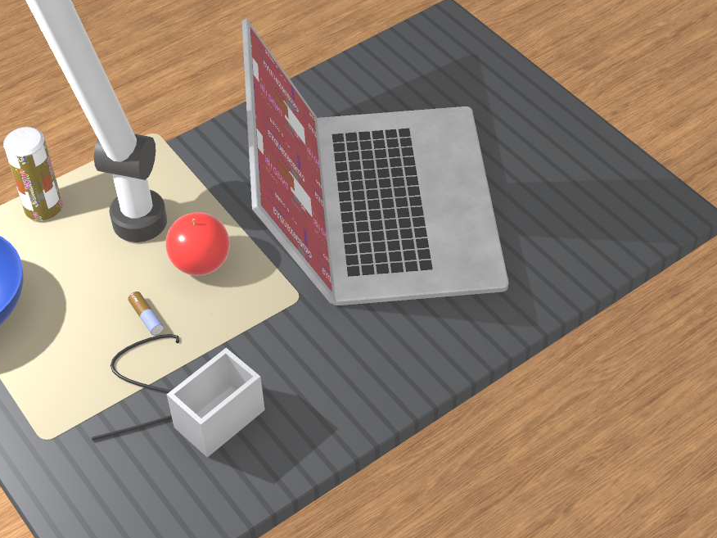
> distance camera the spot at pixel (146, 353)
5.5 feet
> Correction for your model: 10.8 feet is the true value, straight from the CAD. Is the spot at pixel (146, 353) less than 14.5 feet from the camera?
Yep
